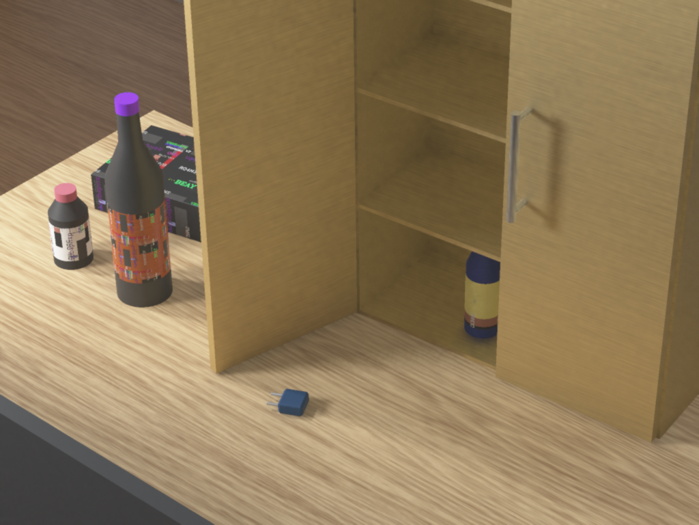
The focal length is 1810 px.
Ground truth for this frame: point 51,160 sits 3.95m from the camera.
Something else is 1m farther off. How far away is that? It works out to 4.95m.
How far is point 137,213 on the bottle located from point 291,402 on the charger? A straight line from point 137,213 on the bottle to point 291,402 on the charger would be 0.33m long.
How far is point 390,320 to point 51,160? The distance from point 390,320 to point 51,160 is 1.74m.
